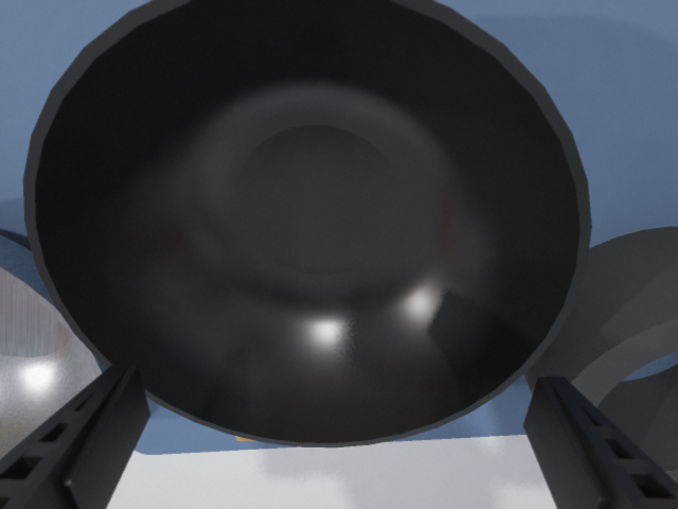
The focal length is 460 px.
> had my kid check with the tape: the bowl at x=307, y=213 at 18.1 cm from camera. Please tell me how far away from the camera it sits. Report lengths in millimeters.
181mm.
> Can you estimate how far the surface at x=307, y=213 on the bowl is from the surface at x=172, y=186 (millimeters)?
51mm.
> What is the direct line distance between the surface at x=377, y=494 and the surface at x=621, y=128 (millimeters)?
256mm.
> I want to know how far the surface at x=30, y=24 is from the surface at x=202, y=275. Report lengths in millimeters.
102mm.
